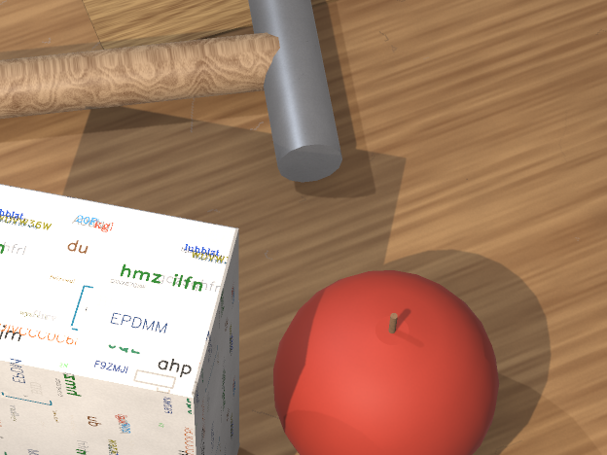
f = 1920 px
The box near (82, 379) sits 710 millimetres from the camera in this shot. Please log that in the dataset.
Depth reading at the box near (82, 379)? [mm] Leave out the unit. 710
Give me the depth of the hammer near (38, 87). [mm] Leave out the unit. 978
